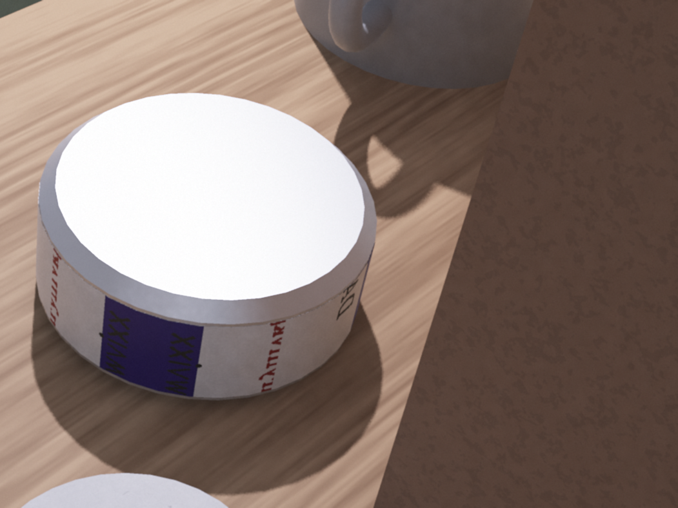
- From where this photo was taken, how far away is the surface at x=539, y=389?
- ~25.2 cm
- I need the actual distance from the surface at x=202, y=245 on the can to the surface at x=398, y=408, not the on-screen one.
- ~6.6 cm
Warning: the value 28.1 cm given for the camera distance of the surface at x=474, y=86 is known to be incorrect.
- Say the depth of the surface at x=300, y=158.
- ~36.2 cm
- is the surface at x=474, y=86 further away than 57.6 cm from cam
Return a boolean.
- False
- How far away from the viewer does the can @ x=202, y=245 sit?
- ~33.2 cm
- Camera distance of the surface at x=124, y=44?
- ~44.4 cm
